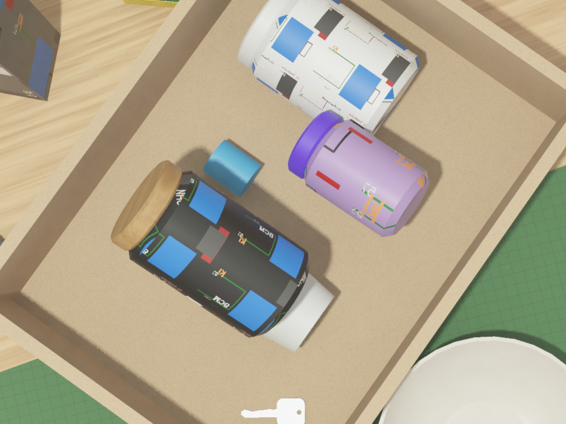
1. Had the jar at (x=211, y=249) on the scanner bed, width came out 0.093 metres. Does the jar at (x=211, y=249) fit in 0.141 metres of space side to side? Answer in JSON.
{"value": true}
